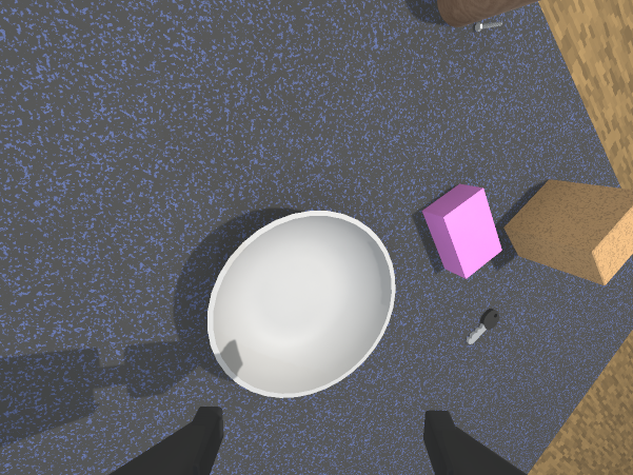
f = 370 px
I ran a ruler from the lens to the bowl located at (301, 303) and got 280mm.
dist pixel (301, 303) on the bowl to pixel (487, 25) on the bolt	255mm
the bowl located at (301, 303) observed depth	280mm
